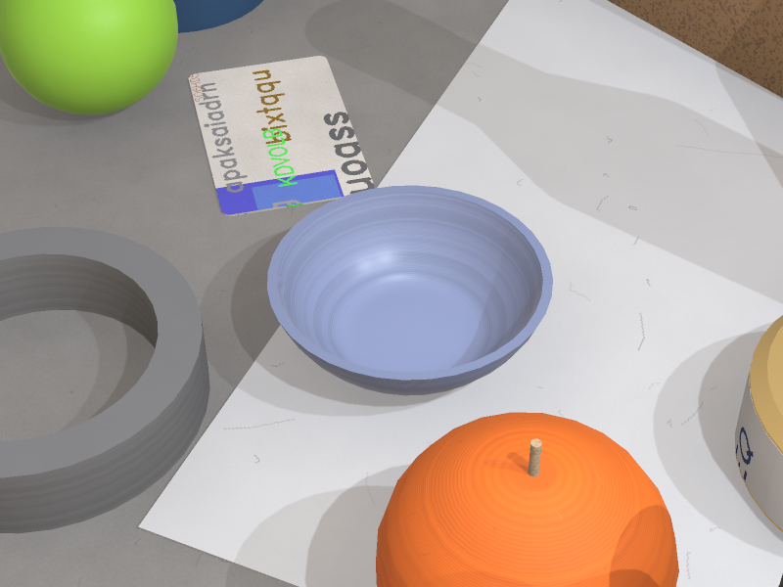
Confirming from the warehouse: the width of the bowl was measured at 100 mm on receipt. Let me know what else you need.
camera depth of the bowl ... 557 mm
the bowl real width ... 100 mm
